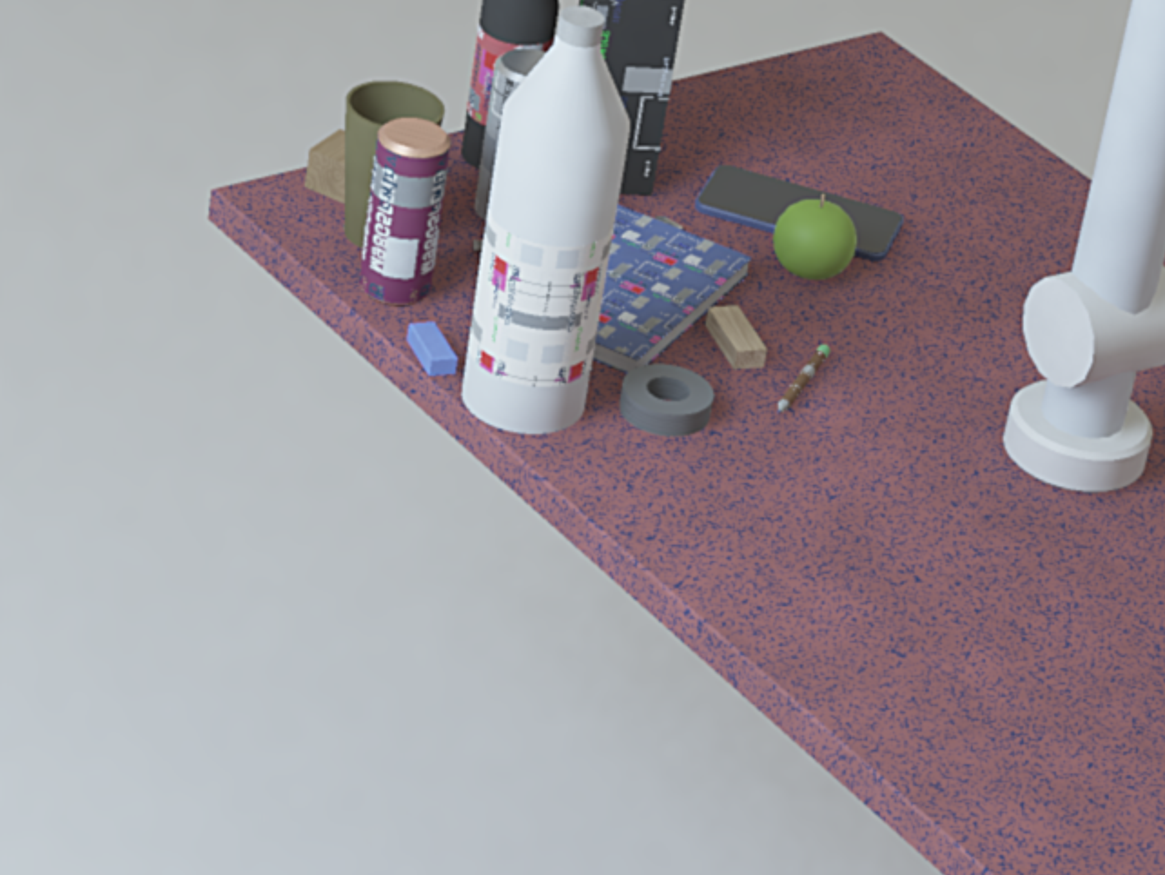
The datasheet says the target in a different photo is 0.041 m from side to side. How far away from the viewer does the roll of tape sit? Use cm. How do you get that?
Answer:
Real span ~ 6.5 cm
Endpoints: (621, 392), (710, 408)
Apparent span = sqrt((710 - 621)**2 + (408 - 392)**2) = 90 px
Focal length ~ 4130 px
Distance = focal length * real span / apparent span = 4130 * 6.5 / 90 = 298.3 cm
